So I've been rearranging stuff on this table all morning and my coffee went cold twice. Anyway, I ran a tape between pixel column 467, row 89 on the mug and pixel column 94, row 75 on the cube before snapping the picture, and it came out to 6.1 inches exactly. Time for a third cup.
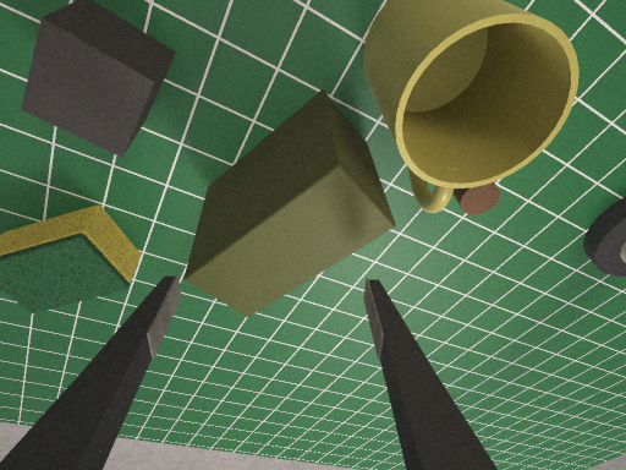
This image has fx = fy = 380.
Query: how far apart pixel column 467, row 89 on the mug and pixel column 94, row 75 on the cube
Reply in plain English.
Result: Pixel column 467, row 89 on the mug and pixel column 94, row 75 on the cube are 6.1 inches apart.
